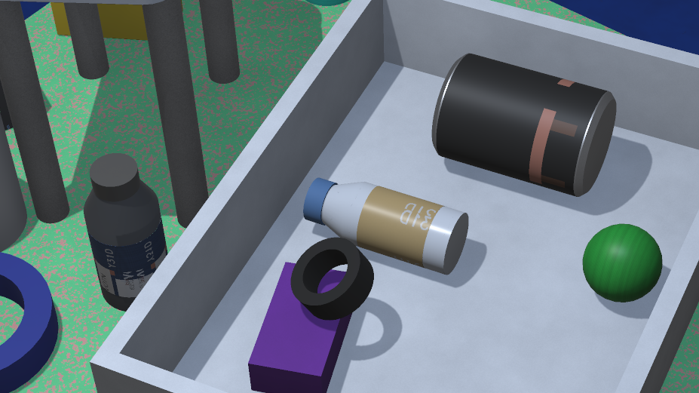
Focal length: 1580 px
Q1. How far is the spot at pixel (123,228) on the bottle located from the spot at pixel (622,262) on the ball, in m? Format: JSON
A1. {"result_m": 0.315}

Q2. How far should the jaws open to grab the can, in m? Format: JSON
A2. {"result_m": 0.073}

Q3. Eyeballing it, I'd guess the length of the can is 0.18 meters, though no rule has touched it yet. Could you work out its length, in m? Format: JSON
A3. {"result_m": 0.122}

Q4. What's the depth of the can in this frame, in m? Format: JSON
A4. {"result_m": 1.055}

